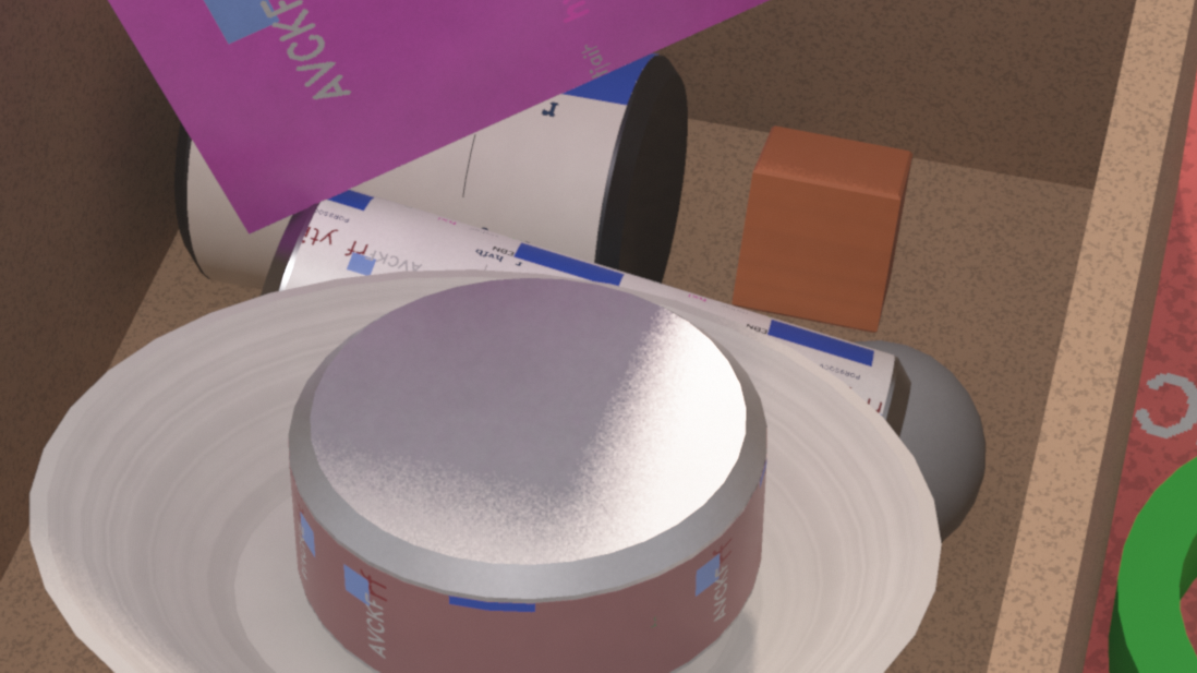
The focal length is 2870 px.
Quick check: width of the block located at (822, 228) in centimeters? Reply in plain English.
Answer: 3.2 cm
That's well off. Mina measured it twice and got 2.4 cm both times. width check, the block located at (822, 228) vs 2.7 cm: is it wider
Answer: nope
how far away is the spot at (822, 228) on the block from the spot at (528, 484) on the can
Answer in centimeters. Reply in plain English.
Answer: 9.6 cm
